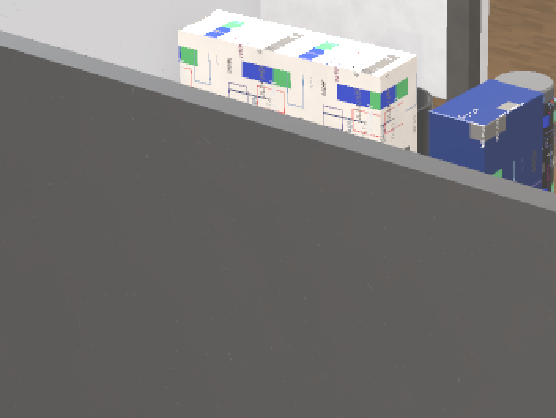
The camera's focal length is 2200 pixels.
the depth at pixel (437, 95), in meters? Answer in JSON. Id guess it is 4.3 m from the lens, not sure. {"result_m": 4.87}
